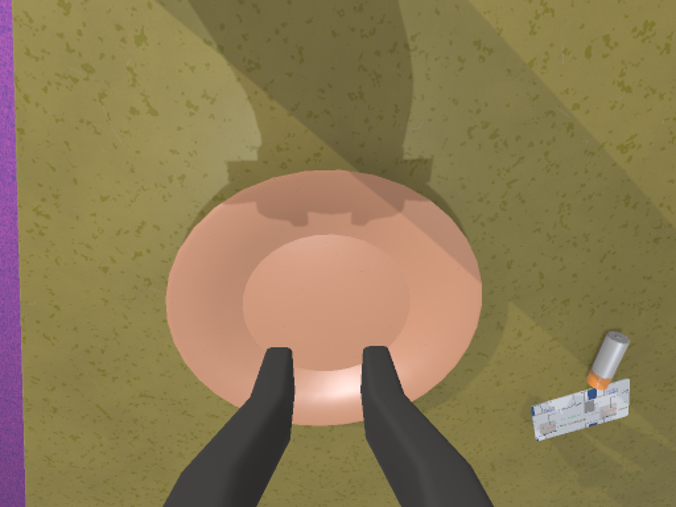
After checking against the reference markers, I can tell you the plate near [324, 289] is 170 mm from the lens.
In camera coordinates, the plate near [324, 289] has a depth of 170 mm.
